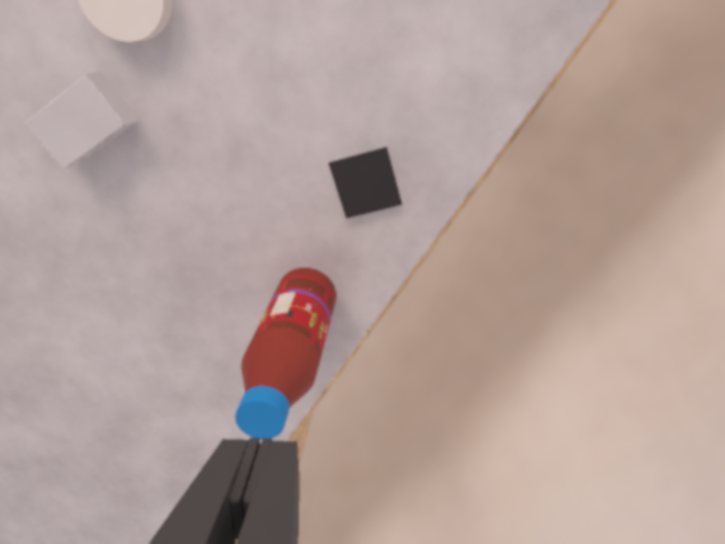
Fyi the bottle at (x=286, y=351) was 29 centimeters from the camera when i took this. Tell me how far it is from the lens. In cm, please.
29 centimeters
